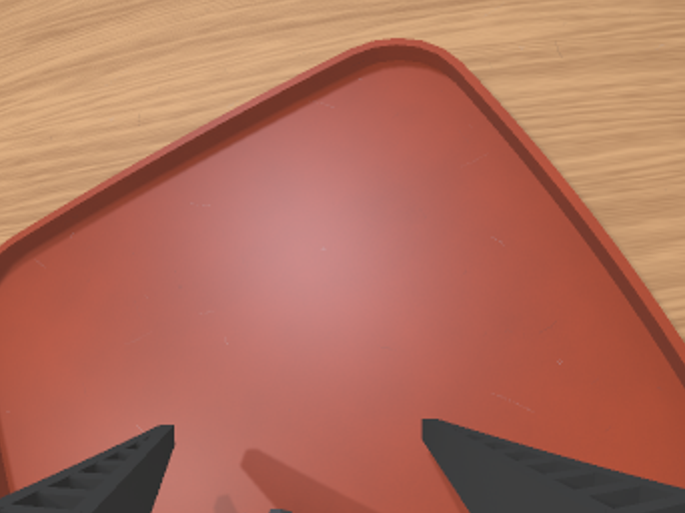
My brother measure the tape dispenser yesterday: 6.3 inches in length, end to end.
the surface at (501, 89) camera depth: 9 inches
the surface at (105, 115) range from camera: 10 inches
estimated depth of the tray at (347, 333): 8 inches
